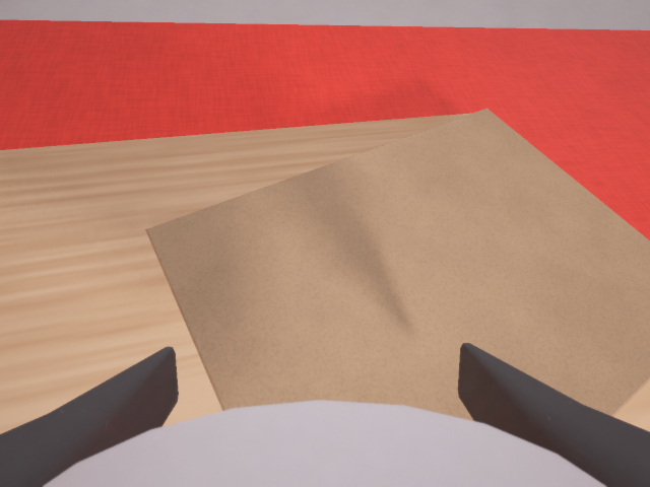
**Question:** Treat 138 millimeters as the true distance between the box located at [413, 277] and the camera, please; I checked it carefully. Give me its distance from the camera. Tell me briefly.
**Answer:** 138 millimeters, as you mentioned.

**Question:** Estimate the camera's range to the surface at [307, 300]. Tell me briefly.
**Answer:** 128 millimeters from the camera.

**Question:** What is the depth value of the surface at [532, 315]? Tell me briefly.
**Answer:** 135 millimeters.

